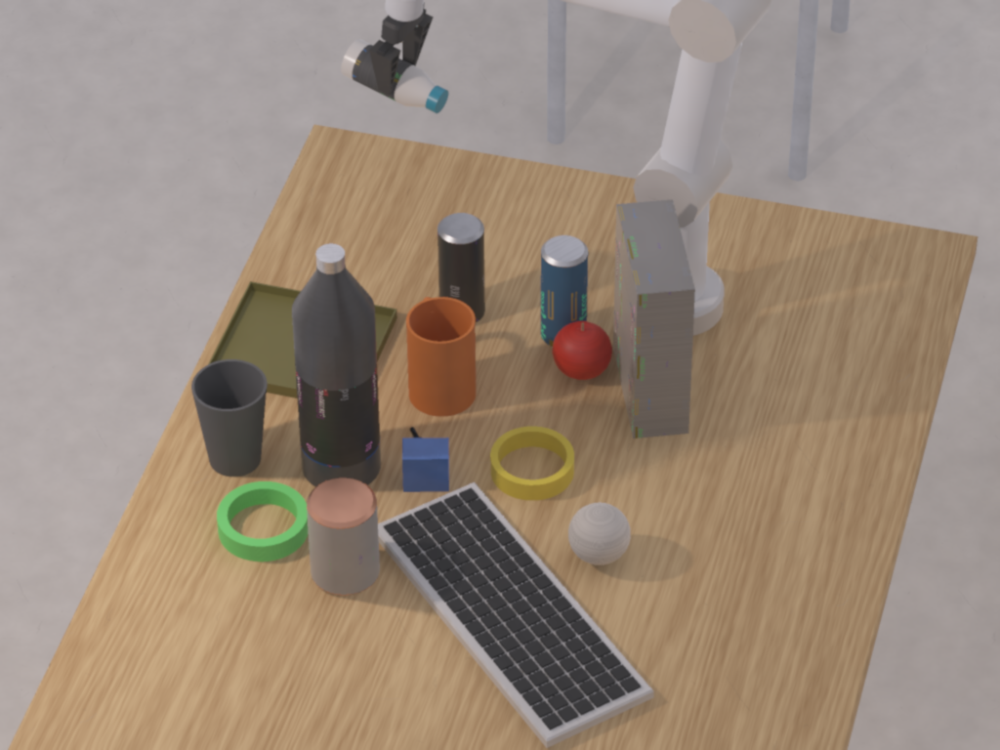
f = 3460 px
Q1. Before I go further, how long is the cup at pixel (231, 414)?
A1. ~0.4 feet

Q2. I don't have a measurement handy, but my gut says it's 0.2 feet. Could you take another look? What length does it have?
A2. ~0.4 feet

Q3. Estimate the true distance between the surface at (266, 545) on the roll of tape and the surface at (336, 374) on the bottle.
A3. ~0.7 feet

